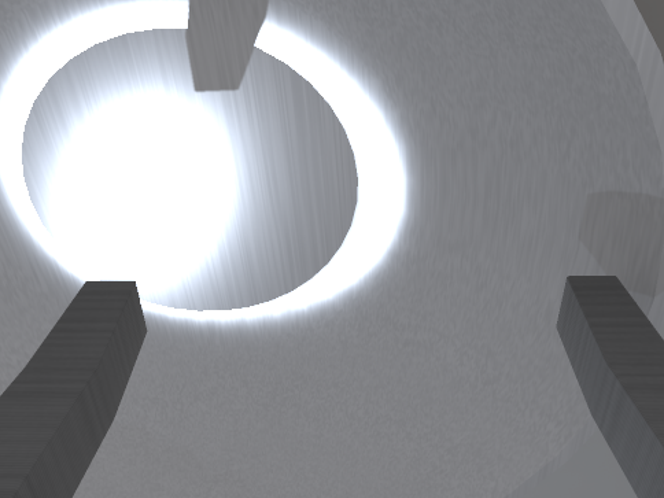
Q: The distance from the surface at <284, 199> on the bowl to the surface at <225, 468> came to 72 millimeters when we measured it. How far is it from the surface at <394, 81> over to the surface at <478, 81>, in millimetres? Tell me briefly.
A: I get 18 millimeters.
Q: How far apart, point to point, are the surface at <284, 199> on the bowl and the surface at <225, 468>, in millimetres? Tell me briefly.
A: The stated value is 72 millimeters.
